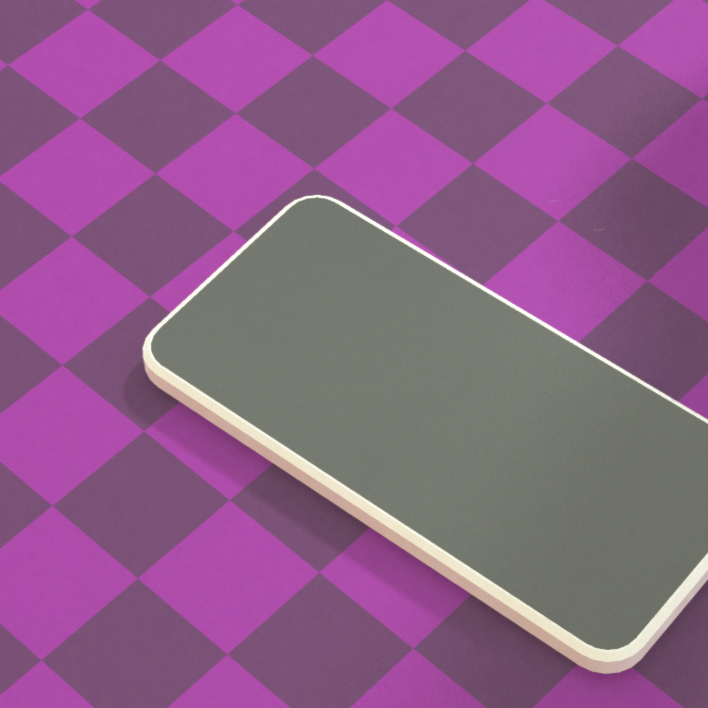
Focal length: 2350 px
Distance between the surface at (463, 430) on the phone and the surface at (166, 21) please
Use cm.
16.4cm
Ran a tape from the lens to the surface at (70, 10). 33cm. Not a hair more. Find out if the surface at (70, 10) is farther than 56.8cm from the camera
no
